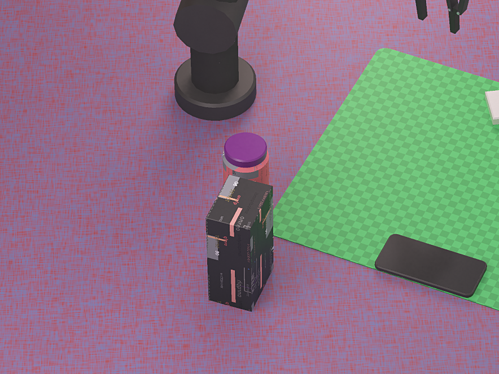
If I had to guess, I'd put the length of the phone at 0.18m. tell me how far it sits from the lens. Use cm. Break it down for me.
Actual size ≈ 15.0 cm
Edge pixels: (381, 249), (480, 281)
Apparent size = √((480 − 381)² + (281 − 249)²) = 104 px
Focal length ≈ 2530 px
Depth = focal length × actual size ÷ apparent size = 2530 × 15.0 ÷ 104 = 364.9 cm
